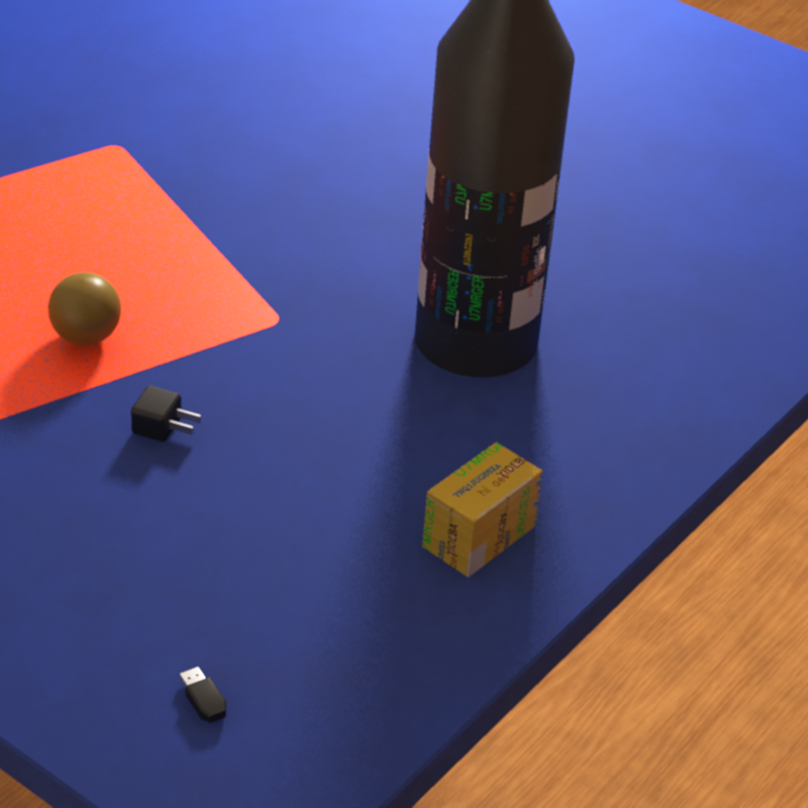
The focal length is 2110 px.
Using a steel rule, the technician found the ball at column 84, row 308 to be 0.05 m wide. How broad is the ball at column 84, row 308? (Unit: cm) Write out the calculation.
Physical size = 5.0 cm, as given
So the width is 5.0 cm.
